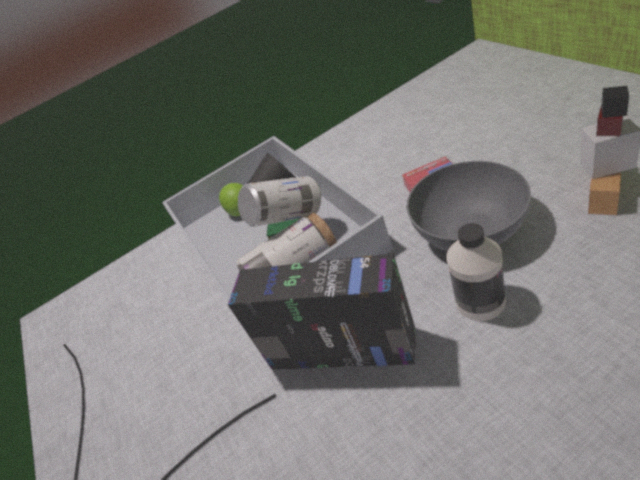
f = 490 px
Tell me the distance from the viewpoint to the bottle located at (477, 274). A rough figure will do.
About 59 cm
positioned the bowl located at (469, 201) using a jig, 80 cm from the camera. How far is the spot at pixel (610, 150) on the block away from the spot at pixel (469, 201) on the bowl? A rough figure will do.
About 21 cm
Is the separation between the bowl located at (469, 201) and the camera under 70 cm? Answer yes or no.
No
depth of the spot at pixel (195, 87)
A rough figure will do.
About 360 cm
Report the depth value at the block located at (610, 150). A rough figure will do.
About 67 cm
